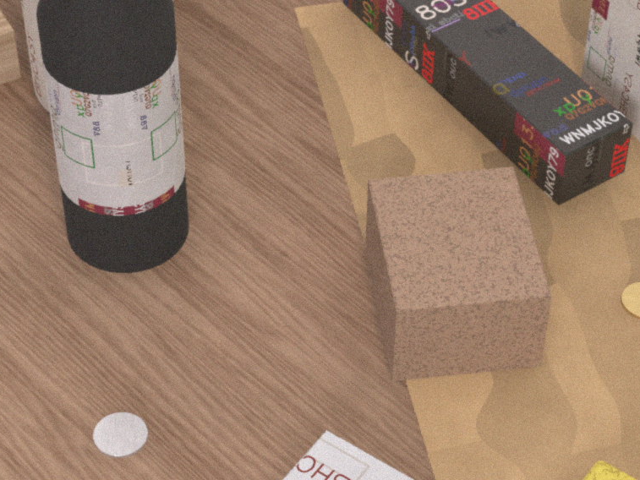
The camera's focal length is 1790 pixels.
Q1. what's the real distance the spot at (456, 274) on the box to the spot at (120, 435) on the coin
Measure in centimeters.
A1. 16.5

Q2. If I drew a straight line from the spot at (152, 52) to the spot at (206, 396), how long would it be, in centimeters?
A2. 15.8

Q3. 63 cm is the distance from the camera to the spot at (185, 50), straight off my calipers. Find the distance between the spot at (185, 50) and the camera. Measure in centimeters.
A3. 63

